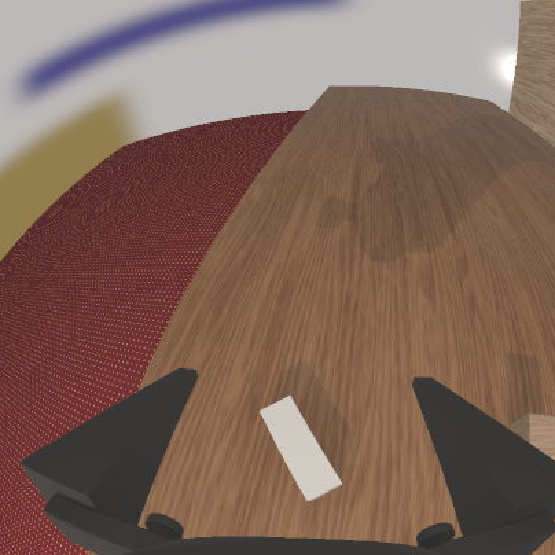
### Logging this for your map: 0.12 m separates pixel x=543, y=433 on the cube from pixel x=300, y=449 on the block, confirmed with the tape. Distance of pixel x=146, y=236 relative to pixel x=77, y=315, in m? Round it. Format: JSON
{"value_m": 0.58}

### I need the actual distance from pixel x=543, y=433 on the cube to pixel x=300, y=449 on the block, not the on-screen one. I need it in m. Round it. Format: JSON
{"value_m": 0.12}

